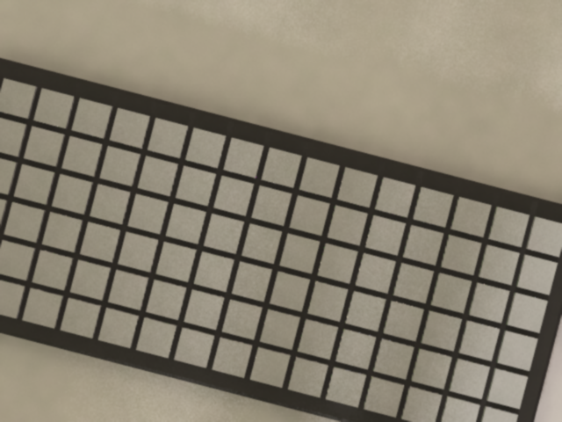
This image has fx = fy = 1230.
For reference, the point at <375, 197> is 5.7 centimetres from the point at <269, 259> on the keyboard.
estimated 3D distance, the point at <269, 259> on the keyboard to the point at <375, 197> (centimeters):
5.7
